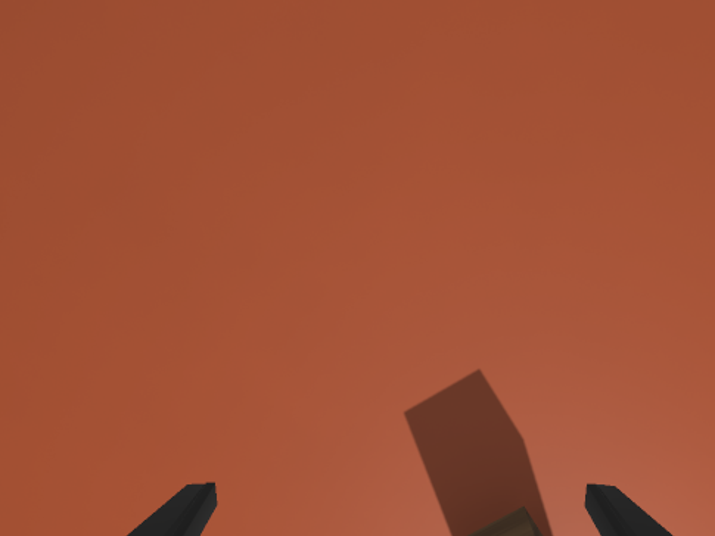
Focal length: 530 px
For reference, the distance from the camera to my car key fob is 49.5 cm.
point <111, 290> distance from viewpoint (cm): 20.4
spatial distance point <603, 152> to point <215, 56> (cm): 13.4
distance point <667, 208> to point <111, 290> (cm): 20.2
